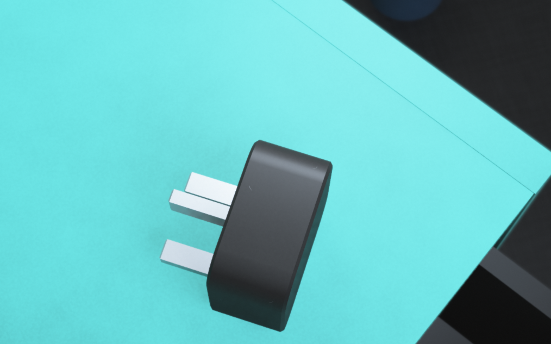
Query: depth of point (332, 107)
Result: 38.3 cm
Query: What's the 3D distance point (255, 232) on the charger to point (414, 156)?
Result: 7.7 cm
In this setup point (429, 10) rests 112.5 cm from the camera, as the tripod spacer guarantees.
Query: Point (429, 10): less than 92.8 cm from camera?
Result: No
